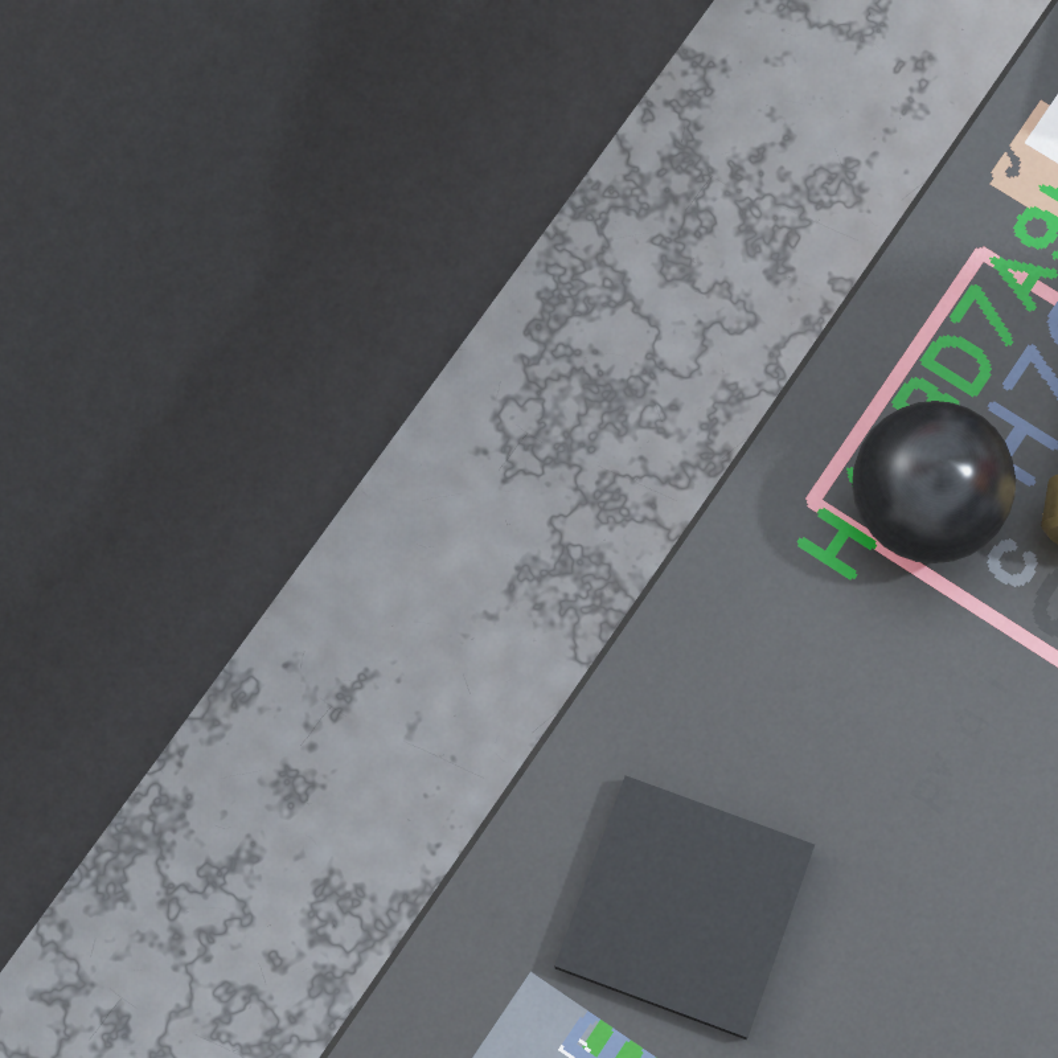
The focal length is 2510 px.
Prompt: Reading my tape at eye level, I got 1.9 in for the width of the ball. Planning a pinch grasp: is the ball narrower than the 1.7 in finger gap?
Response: no

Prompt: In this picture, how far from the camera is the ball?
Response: 29.1 in

